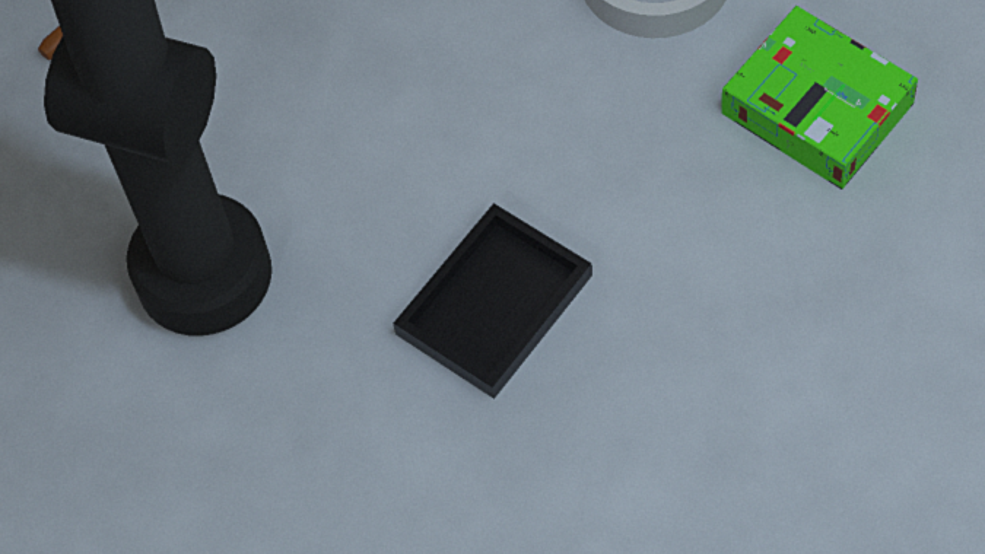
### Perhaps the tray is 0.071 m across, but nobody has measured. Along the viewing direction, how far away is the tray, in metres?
1.198

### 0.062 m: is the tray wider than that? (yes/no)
Yes.

